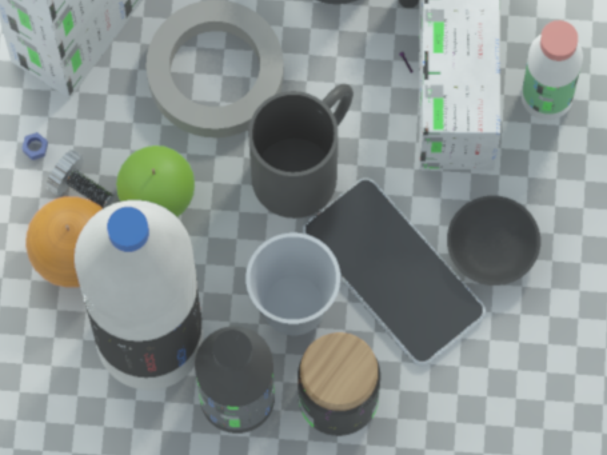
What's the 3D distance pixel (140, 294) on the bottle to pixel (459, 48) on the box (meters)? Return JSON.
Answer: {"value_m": 0.38}
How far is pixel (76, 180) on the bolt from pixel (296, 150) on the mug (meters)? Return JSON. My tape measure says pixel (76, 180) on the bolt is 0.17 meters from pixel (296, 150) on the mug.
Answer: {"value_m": 0.17}
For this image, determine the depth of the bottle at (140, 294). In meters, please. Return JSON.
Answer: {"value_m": 2.07}
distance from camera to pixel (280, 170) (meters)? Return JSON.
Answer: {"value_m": 2.33}
